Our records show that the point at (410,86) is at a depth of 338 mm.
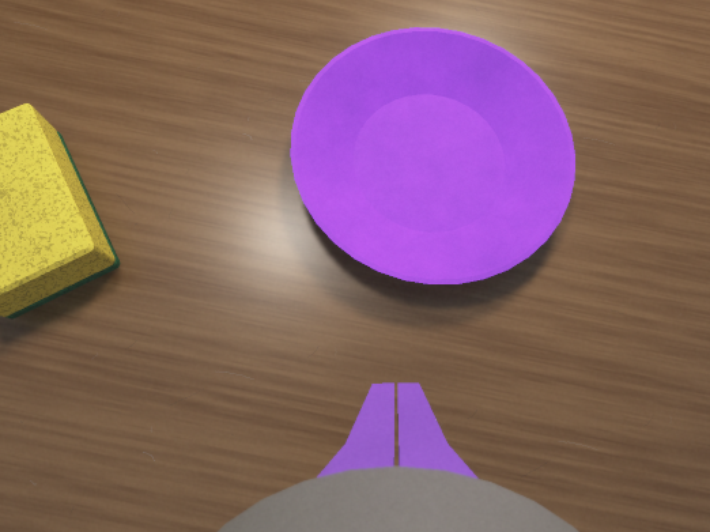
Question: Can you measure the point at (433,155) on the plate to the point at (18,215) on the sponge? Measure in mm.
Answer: 239 mm.

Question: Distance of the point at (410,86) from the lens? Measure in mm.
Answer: 338 mm.

